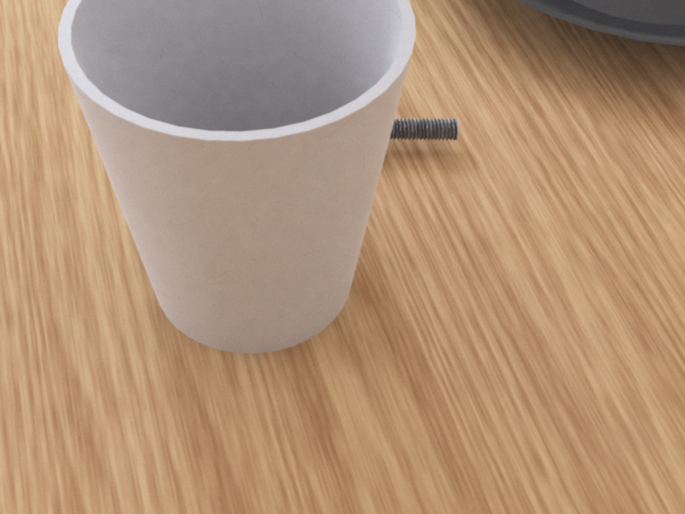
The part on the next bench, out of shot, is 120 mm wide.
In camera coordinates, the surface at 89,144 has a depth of 367 mm.
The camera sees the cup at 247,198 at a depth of 248 mm.
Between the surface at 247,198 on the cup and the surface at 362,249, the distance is 94 mm.
